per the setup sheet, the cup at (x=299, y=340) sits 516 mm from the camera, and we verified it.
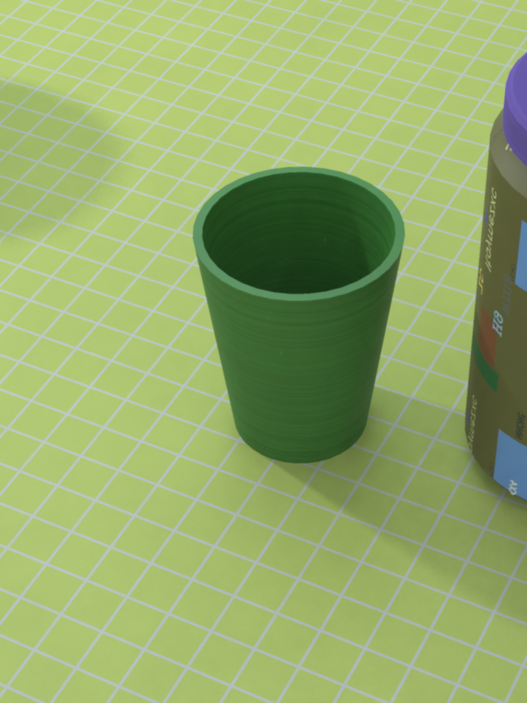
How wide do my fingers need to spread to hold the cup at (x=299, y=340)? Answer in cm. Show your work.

Depth ≈ 51.6 cm (your figure)
Endpoints: (205, 294), (385, 331)
Size in pixels = √((385 − 205)² + (331 − 294)²) = 184 px
Focal length ≈ 1610 px
Physical size = depth × size in pixels / focal length = 51.6 × 184 / 1610 = 5.9 cm
